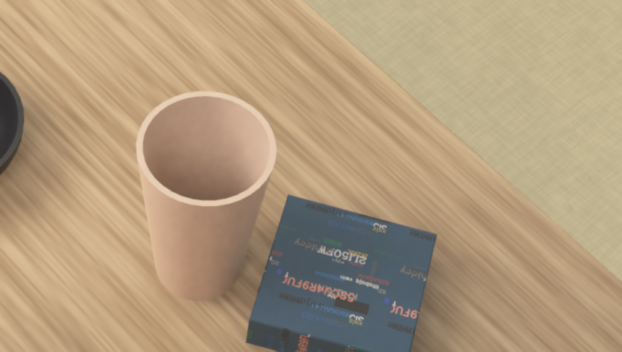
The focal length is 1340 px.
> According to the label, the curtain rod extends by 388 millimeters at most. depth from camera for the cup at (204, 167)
694 millimeters
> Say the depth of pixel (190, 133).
671 millimeters
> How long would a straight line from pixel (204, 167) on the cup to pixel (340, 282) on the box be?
93 millimeters
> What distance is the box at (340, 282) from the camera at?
697 millimeters
